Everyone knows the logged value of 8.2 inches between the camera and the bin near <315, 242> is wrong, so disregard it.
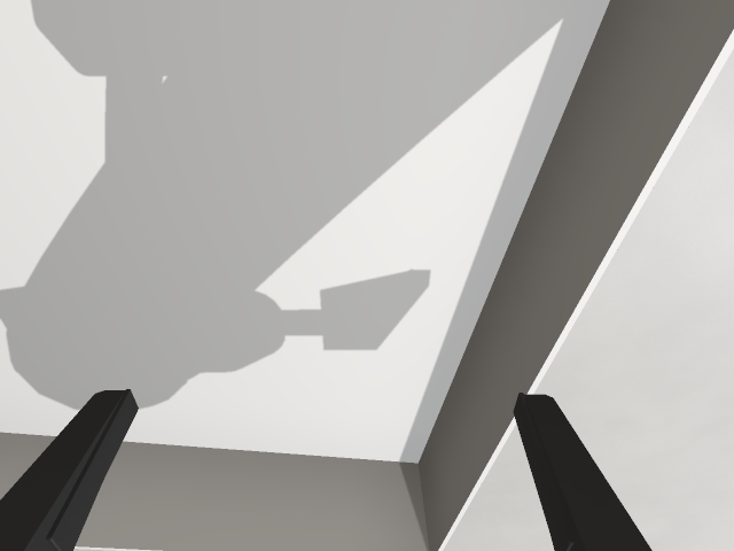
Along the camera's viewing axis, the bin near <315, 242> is 6.8 inches out.
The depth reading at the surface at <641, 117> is 4.3 inches.
